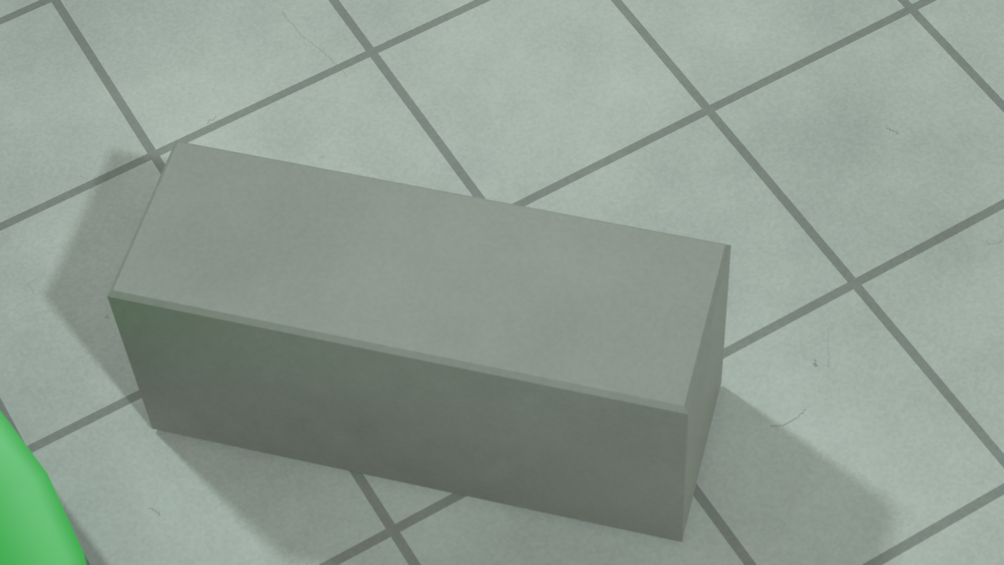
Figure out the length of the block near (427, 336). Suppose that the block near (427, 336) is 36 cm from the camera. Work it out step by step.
Distance from the camera ~ 36.0 cm (from the question)
Opposite edges: (119, 268), (717, 395)
Apparent size = sqrt((717 - 119)**2 + (395 - 268)**2) = 611 px
Focal length ~ 2200 px
True size = distance from the camera * apparent size / focal length = 36.0 * 611 / 2200 = 10.0 cm
